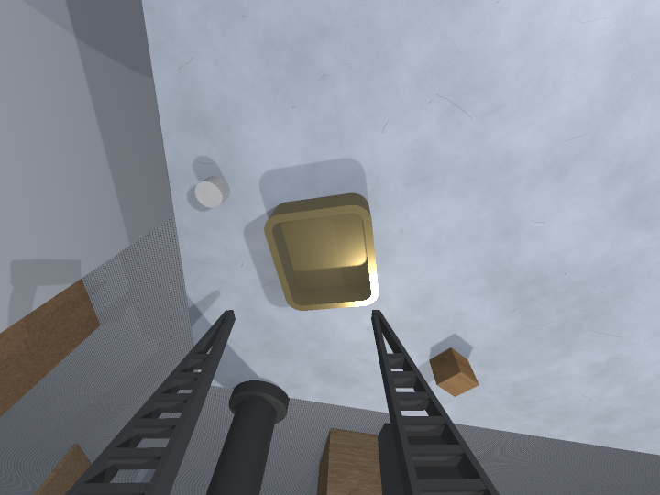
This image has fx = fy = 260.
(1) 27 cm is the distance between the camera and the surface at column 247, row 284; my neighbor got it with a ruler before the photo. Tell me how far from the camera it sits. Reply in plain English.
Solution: It's 27 cm away.
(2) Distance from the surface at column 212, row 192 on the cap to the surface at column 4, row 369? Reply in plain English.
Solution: Straight line: 131 cm.
